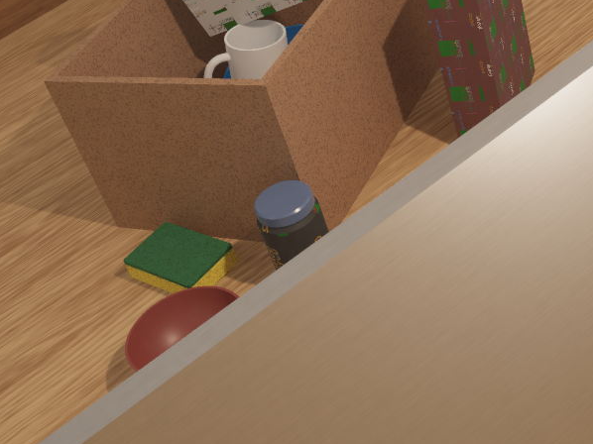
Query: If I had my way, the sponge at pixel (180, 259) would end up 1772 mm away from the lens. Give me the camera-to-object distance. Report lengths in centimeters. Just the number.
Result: 128
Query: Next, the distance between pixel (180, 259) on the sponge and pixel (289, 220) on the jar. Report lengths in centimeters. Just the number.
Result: 17.8
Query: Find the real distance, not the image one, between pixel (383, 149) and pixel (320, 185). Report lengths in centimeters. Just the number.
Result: 15.2
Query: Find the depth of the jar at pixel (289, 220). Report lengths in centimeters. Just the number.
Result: 115.9
